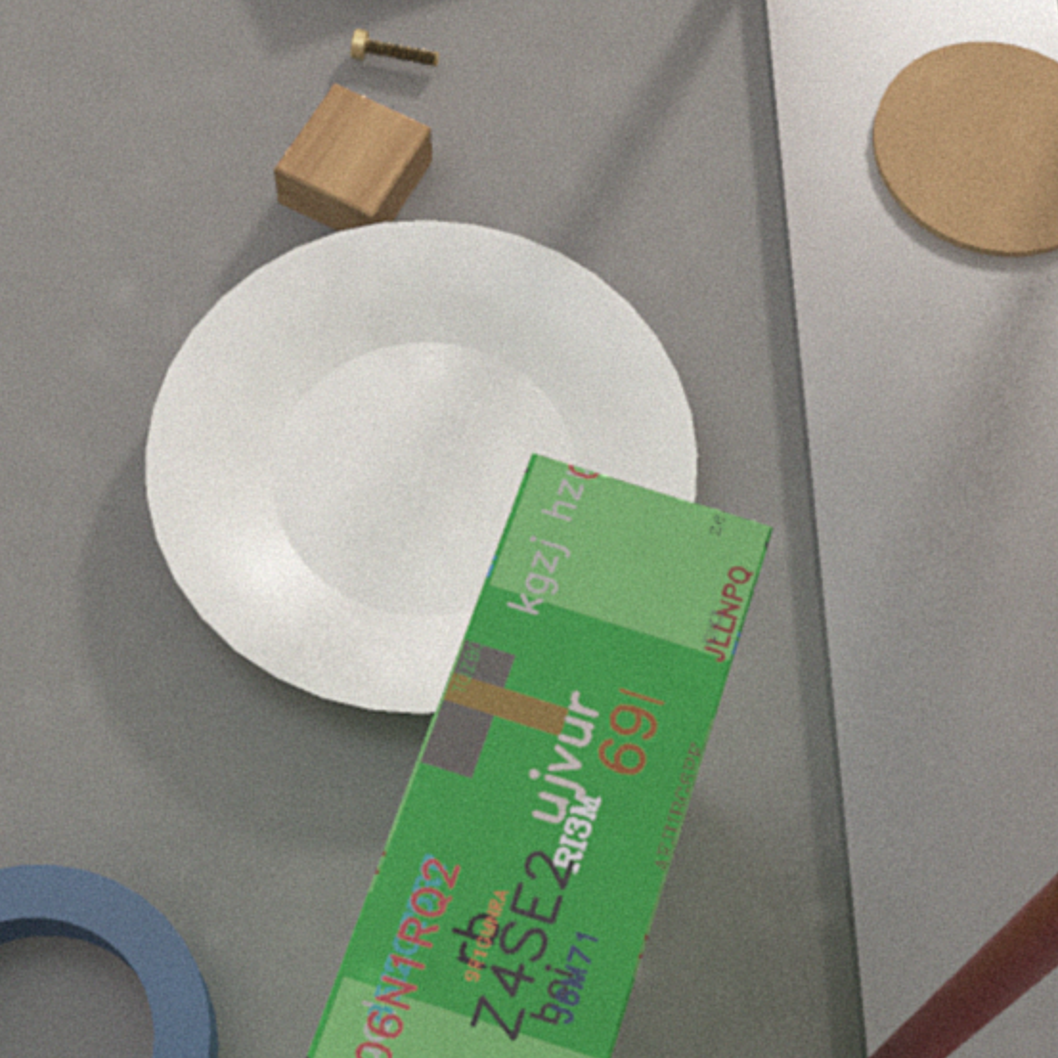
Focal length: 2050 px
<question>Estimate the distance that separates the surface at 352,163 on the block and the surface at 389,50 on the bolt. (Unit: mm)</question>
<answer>roughly 65 millimeters</answer>
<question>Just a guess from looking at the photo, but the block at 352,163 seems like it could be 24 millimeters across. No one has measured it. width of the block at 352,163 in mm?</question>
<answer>roughly 44 millimeters</answer>
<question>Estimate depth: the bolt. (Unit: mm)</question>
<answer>roughly 769 millimeters</answer>
